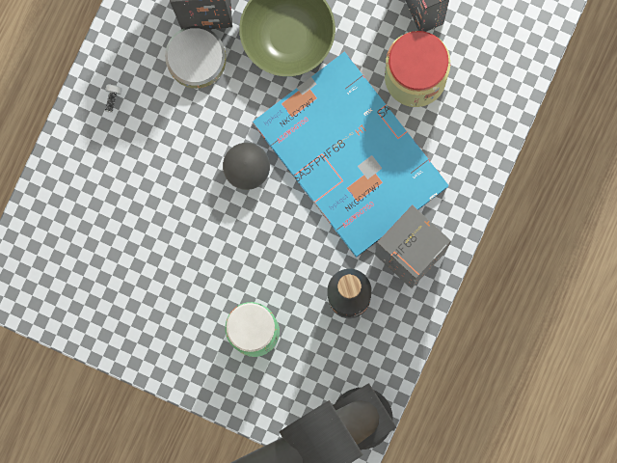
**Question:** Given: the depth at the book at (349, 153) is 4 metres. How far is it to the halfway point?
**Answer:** That comes to 2 metres.

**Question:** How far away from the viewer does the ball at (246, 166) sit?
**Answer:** It's 3.94 metres away.

